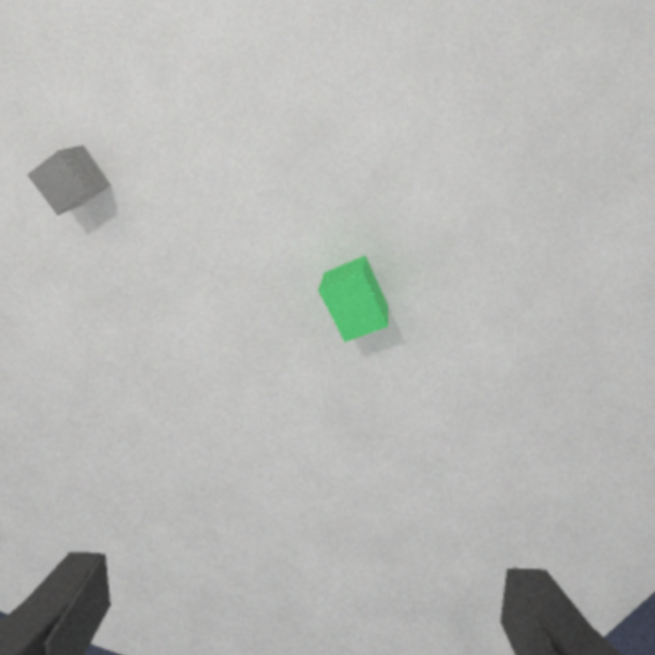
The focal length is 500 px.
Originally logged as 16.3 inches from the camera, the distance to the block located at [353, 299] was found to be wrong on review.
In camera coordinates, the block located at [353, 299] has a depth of 15.2 inches.
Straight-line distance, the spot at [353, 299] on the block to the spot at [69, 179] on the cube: 9.4 inches.
